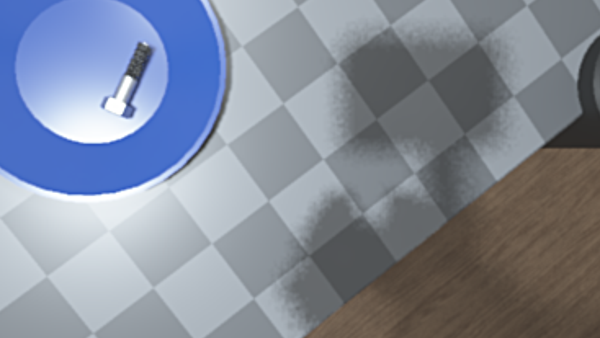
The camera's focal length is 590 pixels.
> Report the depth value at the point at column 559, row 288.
It's roughly 1370 millimetres from the lens.
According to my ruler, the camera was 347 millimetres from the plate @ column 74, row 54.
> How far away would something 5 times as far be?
That comes to 1735 millimetres.
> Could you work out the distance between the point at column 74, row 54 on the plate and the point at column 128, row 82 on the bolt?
I get 39 millimetres.
